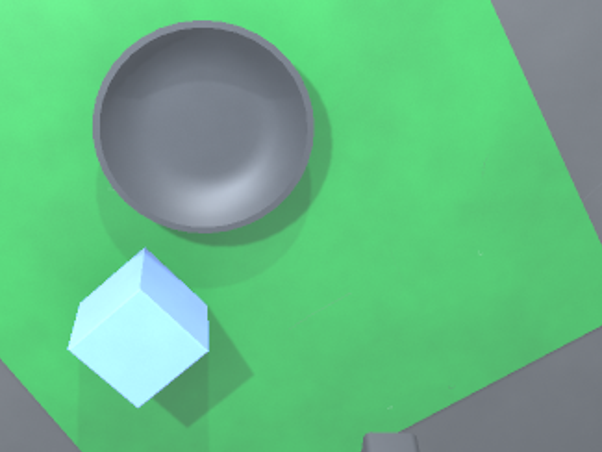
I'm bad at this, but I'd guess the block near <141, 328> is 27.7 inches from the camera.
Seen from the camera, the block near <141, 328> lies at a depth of 14.2 inches.
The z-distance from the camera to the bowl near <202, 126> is 14.6 inches.
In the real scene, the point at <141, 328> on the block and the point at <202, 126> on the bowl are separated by 3.7 inches, point to point.
